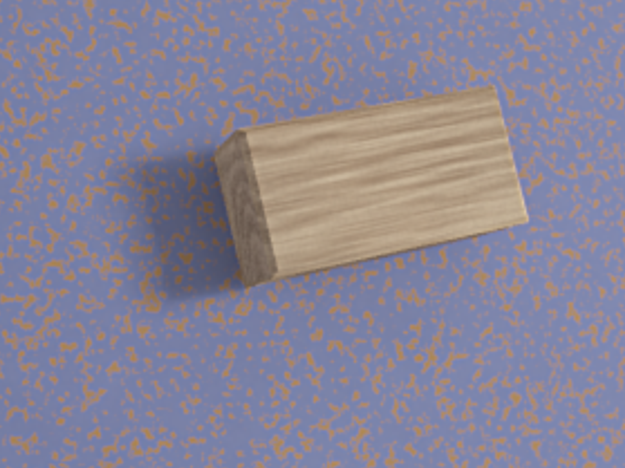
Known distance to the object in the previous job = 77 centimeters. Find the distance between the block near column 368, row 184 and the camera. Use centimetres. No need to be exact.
19 centimeters or so.

